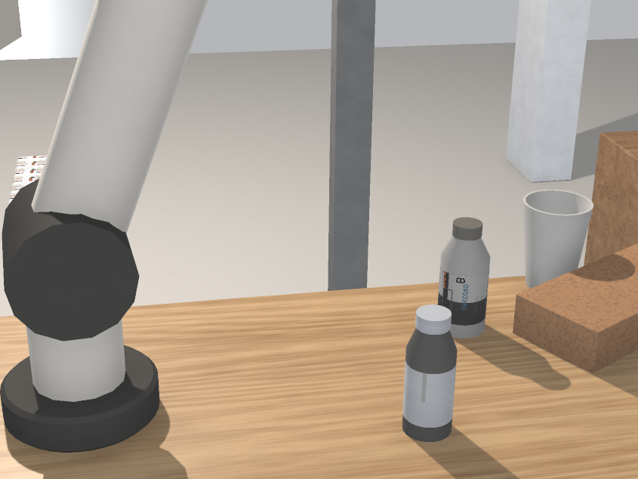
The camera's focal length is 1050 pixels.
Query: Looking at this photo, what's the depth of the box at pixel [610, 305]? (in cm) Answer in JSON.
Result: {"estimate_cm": 105.6}
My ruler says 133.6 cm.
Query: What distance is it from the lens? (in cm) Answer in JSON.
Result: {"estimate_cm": 133.6}
